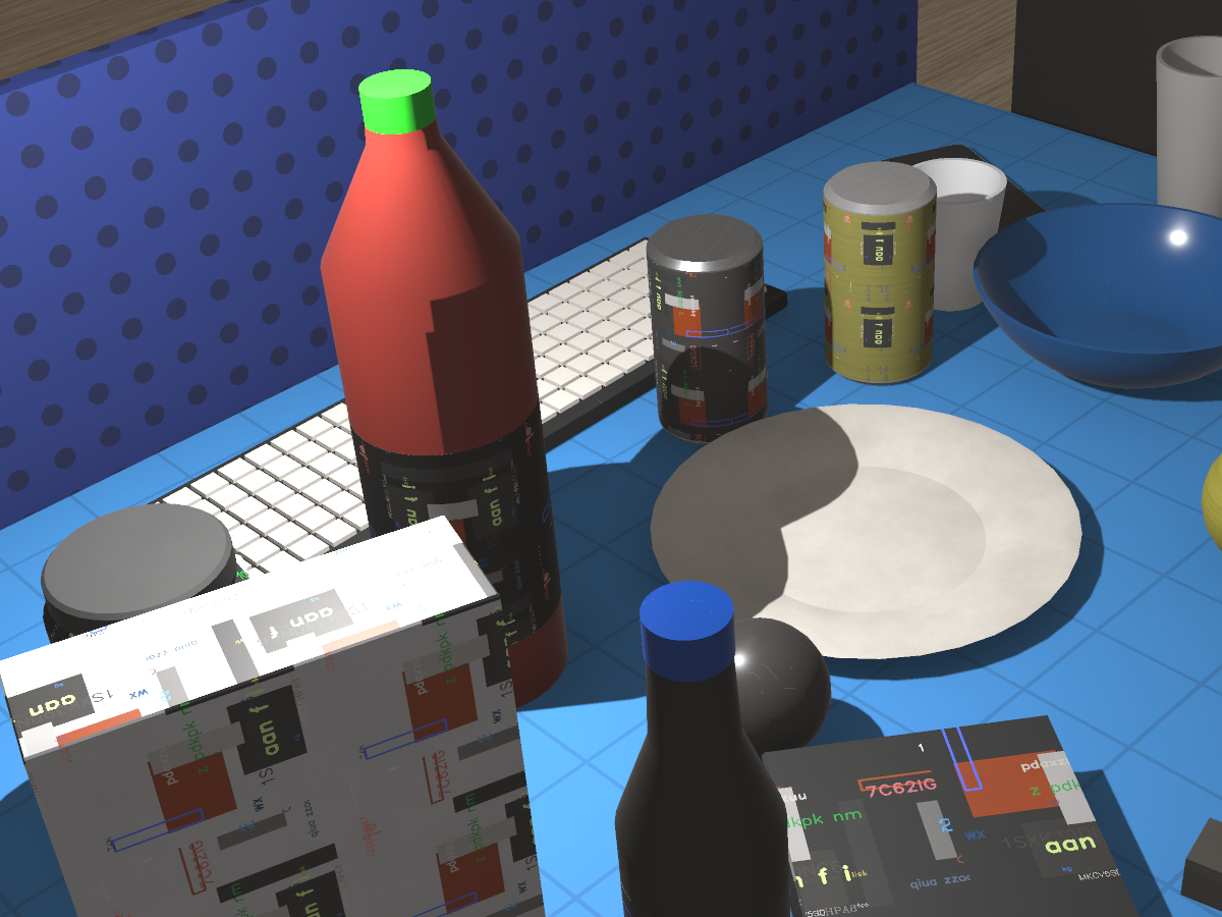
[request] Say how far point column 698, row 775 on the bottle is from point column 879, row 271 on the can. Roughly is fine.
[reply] 21 in
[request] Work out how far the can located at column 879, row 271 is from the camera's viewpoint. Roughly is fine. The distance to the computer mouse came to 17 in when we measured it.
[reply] 41 in
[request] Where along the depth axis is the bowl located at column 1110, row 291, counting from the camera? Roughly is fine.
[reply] 45 in
